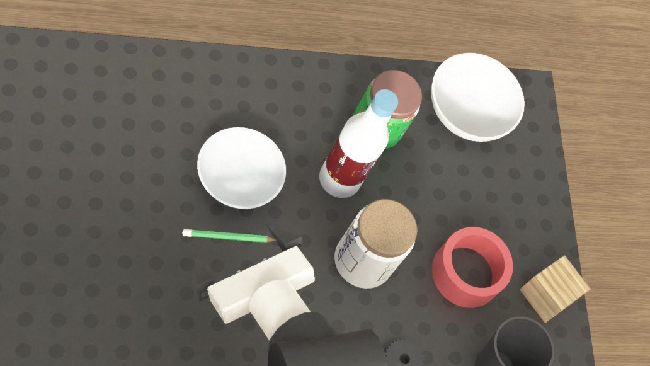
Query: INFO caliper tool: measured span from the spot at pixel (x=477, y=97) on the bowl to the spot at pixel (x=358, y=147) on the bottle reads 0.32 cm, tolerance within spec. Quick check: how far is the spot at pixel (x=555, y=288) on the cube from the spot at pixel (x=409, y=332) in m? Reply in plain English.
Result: Looks like 0.21 metres.
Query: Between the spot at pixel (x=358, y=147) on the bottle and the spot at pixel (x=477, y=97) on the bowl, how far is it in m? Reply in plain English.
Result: That 0.32 cm doesn't fit this picture. I'd estimate 0.32 metres.
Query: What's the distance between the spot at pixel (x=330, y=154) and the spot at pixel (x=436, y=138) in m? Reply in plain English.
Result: Roughly 0.2 metres.
